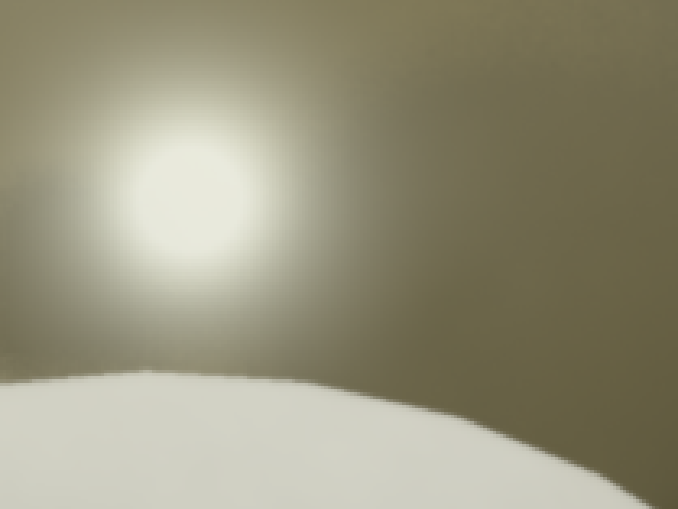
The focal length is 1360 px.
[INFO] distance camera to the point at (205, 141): 9 inches
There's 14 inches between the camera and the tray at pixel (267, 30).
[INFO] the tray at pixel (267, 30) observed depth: 14 inches
